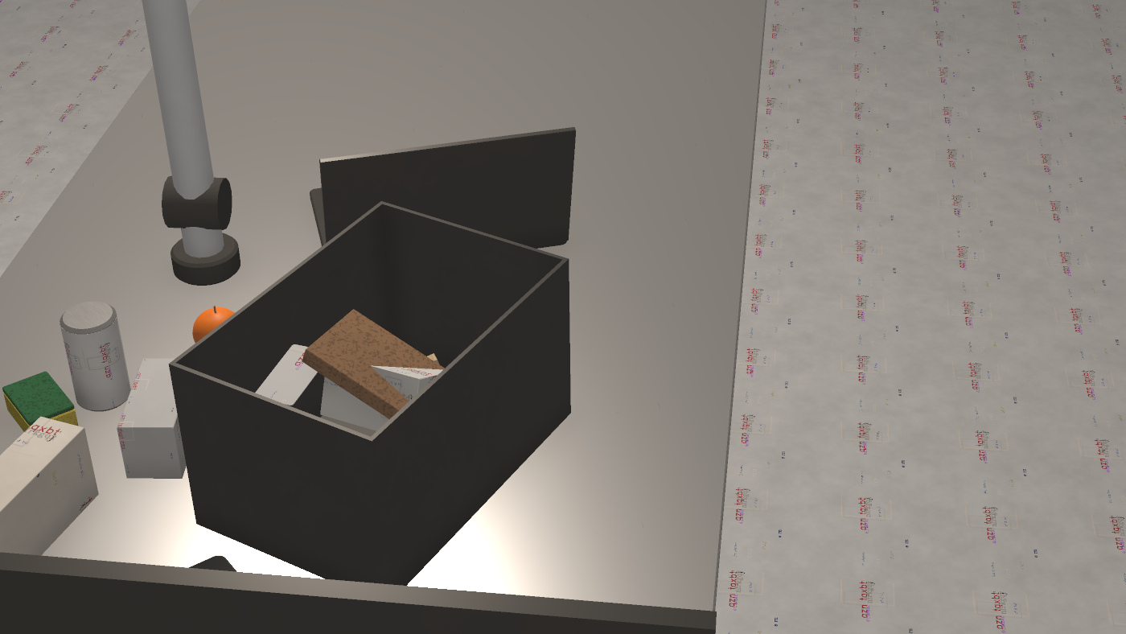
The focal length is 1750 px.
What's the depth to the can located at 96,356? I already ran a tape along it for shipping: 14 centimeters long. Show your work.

Actual size = 14.0 cm (your figure)
Edges: (85, 303), (106, 411)
Size in pixels = √((106 - 85)² + (411 - 303)²) = 110 px
Distance = focal length × actual size / size in pixels = 1750 × 14.0 / 110 = 222.7 cm
